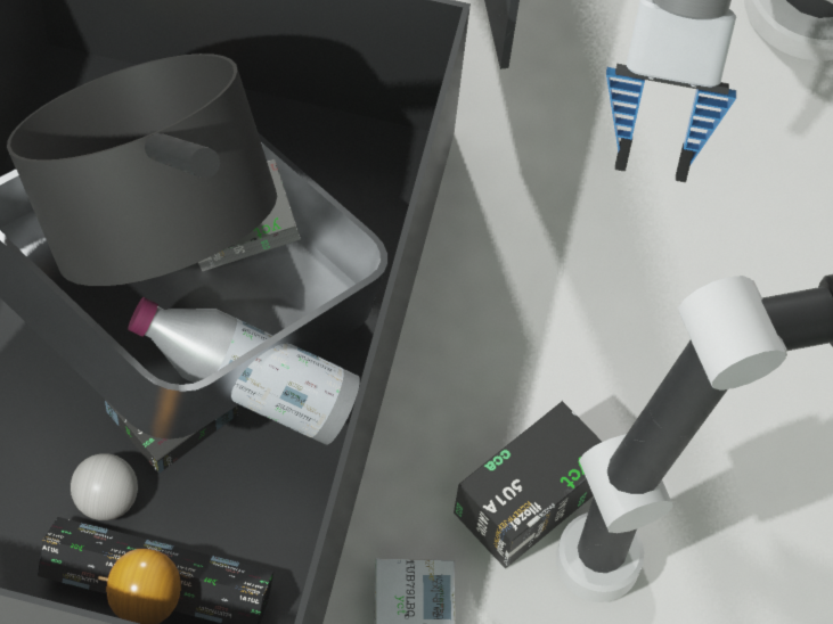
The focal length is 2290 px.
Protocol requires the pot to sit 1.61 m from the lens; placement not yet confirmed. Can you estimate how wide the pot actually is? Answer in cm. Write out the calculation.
Distance from the camera ≈ 185.8 cm
Opposite edges: (33, 208), (258, 133)
Span in pixels = √((258 − 33)² + (208 − 133)²) = 237 px
Physical span = distance from the camera × span in pixels ÷ focal length = 185.8 × 237 ÷ 2290 = 19.2 cm
